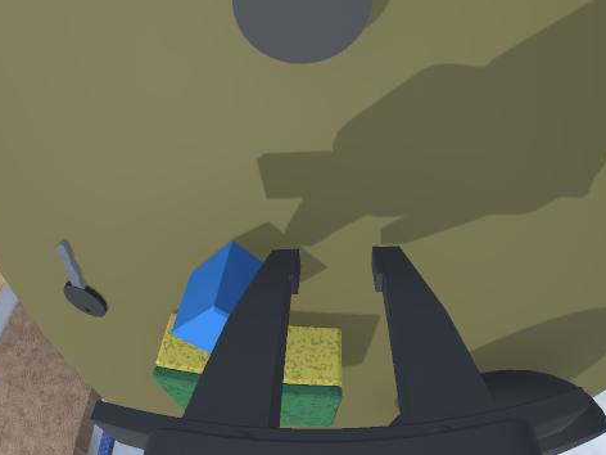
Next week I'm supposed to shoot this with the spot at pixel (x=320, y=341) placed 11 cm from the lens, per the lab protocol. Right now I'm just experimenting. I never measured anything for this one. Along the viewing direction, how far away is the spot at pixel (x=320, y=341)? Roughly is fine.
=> 14 cm
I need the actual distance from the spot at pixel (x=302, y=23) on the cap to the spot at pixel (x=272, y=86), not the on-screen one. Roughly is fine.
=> 2 cm
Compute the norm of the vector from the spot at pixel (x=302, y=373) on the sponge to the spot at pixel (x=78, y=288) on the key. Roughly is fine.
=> 12 cm
